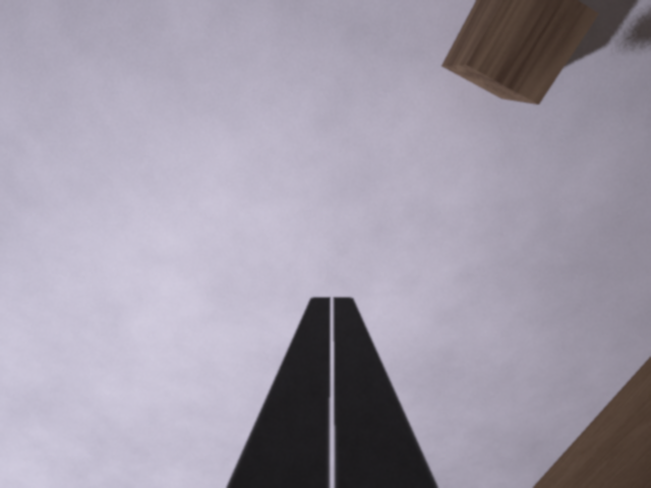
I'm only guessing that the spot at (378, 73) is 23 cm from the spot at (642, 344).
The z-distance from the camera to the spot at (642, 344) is 25 cm.
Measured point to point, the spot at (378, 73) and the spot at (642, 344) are 25 cm apart.
